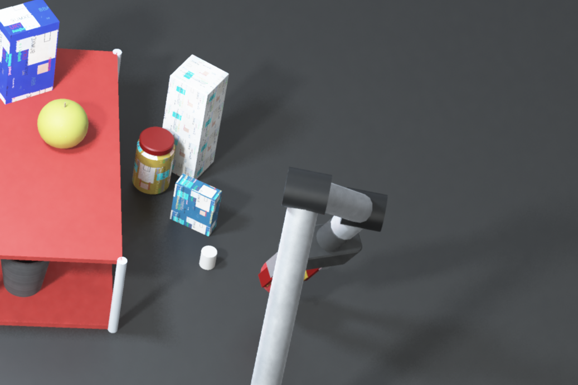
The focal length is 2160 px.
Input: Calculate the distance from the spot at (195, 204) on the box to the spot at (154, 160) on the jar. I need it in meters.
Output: approximately 0.11 m
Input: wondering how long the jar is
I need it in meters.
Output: approximately 0.12 m
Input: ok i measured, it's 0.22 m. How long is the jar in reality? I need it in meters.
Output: 0.22 m
